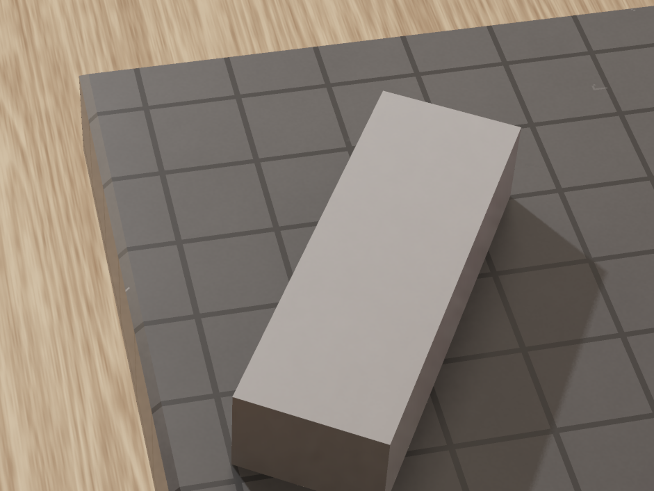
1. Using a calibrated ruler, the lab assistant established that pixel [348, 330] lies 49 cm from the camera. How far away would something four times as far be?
196 cm
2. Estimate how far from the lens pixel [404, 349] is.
approximately 49 cm
